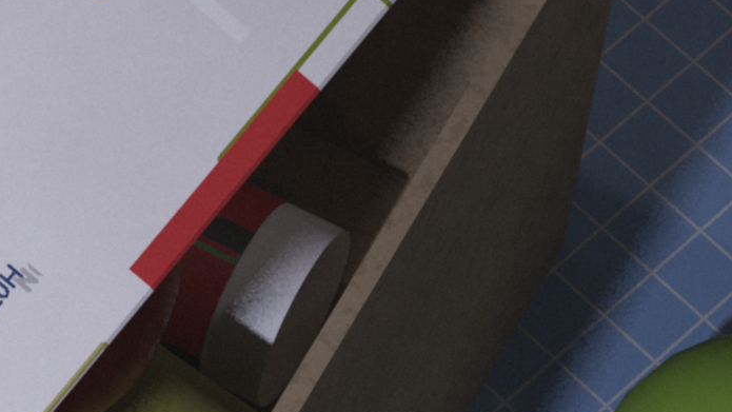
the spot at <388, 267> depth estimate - 28 in
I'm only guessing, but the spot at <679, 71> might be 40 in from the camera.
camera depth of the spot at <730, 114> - 36 in
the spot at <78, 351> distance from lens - 26 in
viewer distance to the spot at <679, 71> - 37 in
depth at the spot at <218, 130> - 26 in
